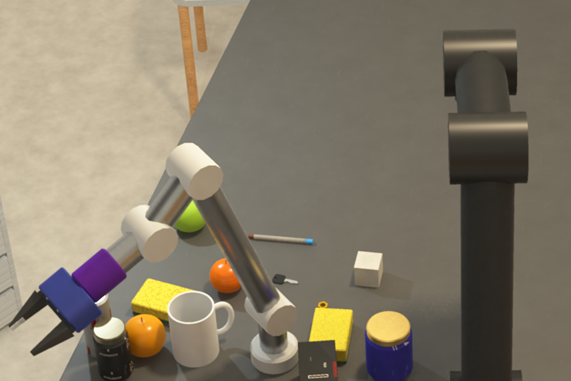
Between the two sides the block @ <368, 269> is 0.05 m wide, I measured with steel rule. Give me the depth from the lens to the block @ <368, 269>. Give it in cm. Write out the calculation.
Real size ≈ 5.0 cm (your figure)
Edge pixels: (354, 268), (383, 270)
Size in the image = sqrt((383 - 354)^2 + (270 - 268)^2) = 29 px
Focal length ≈ 1910 px
Distance from the camera = focal length * real size / size in the image = 1910 * 5.0 / 29 = 329.3 cm
